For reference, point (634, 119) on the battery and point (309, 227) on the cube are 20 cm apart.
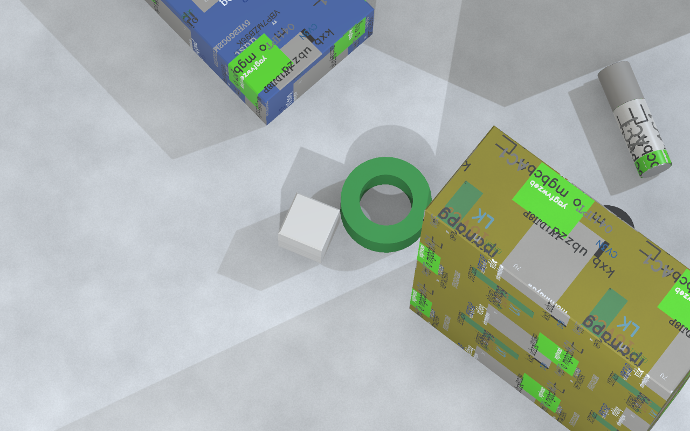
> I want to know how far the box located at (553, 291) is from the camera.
112.7 cm.
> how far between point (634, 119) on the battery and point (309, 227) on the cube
20 cm.
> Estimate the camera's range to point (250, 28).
132.6 cm.
